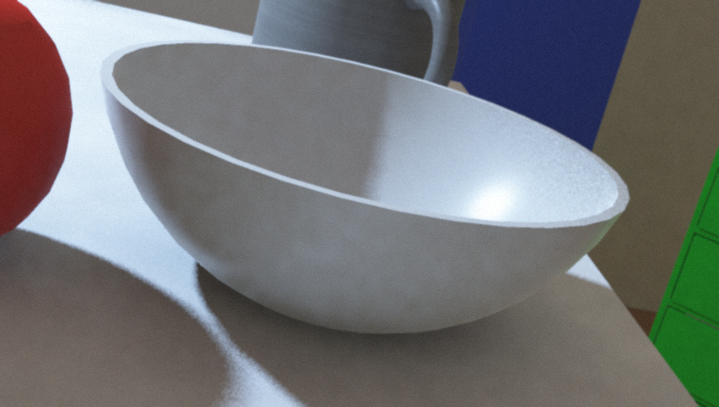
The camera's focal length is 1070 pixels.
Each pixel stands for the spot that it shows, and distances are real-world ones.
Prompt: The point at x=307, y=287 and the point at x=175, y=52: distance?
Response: 107 millimetres

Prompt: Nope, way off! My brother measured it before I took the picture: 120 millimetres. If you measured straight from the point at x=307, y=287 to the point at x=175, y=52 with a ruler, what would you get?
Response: 120 millimetres

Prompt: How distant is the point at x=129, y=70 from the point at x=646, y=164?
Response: 3050 millimetres

